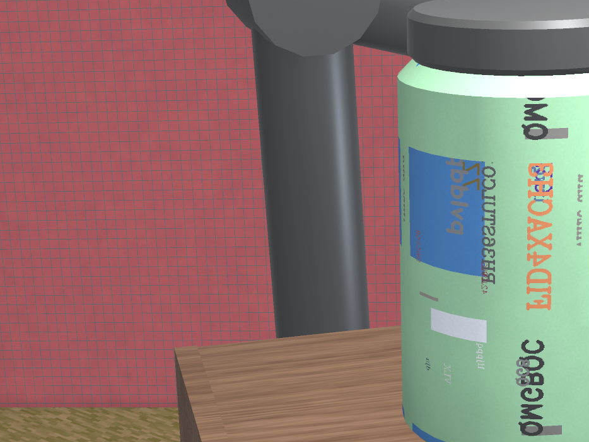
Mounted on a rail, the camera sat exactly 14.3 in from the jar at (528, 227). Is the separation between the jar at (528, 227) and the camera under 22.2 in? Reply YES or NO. YES
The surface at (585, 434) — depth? approximately 15 in
